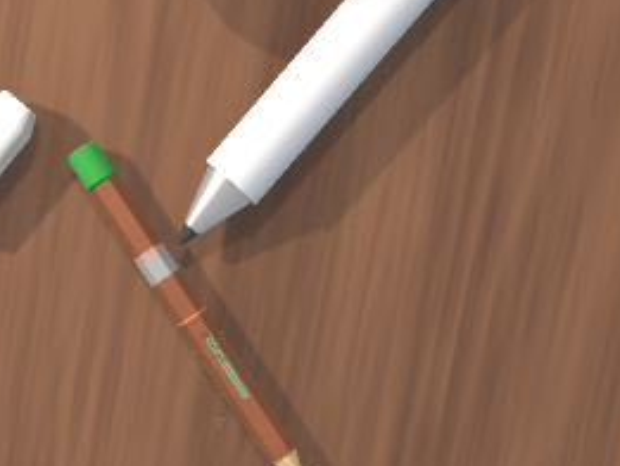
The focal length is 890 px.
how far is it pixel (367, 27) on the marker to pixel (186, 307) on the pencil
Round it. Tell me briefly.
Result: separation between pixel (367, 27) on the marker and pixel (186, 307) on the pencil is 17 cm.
The answer is 17 cm.

